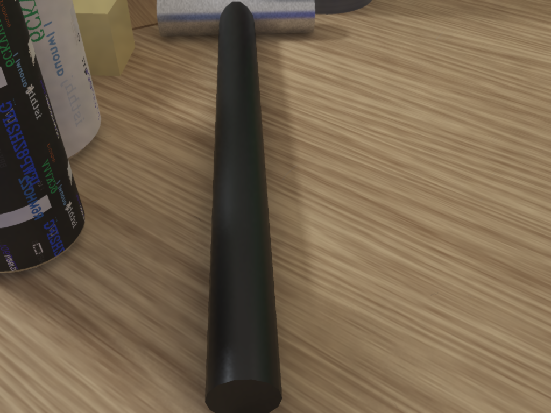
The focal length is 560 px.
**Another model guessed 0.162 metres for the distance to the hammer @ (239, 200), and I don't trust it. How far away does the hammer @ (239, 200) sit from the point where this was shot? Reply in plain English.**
Around 0.235 metres.

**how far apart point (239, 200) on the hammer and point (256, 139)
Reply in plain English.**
roughly 0.05 metres

